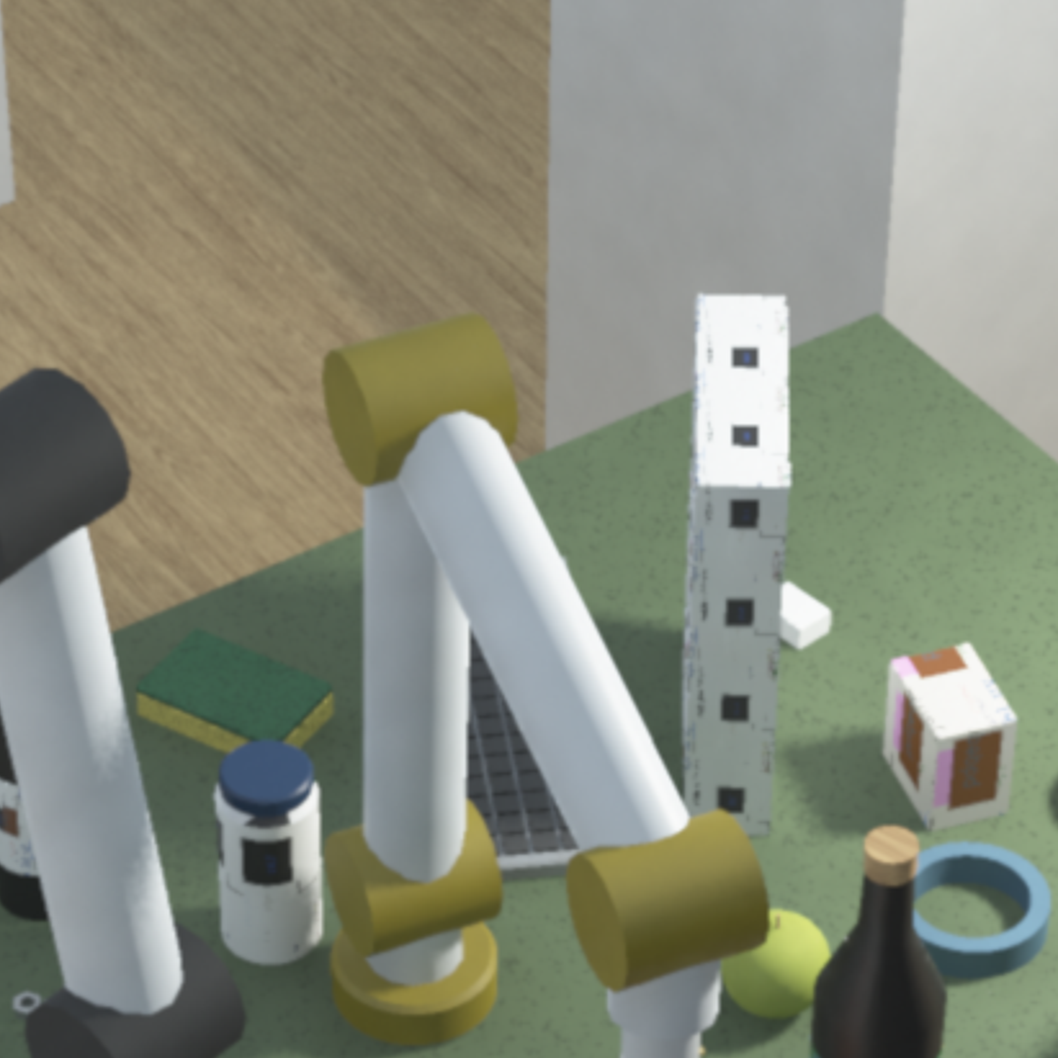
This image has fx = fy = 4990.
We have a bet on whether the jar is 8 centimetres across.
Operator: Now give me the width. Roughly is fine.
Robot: 6 centimetres
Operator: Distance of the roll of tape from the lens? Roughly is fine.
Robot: 317 centimetres
